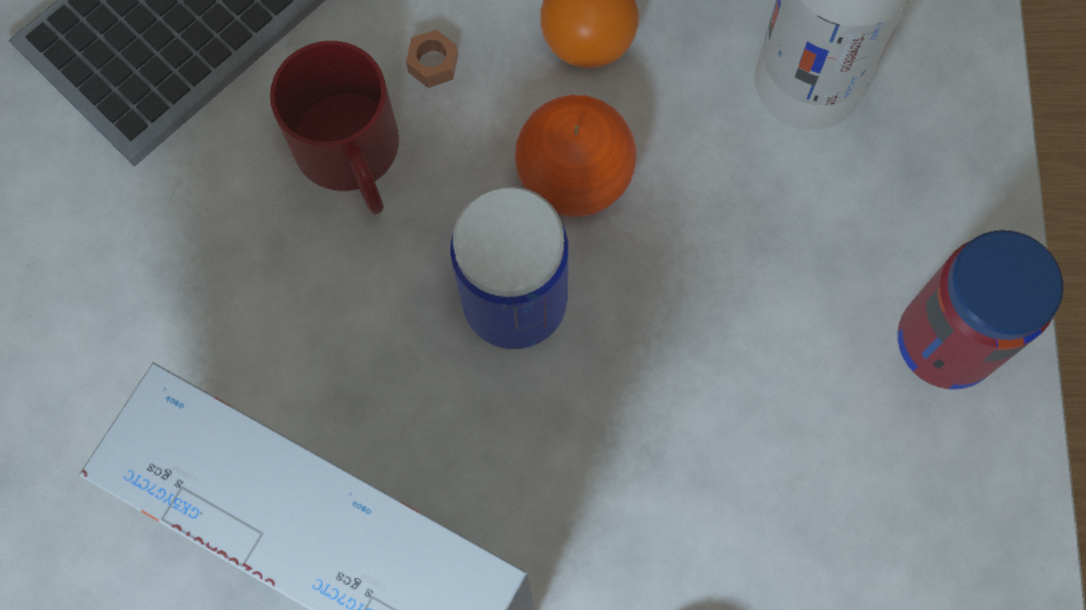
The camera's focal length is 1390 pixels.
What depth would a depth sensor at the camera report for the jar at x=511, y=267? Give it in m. It's about 0.796 m away.
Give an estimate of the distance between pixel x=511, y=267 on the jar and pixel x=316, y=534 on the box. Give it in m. Estimated: 0.24 m.
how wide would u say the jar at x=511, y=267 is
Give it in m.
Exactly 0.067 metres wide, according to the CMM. 0.067 m wide.
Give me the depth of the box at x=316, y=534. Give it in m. It's 0.602 m away.
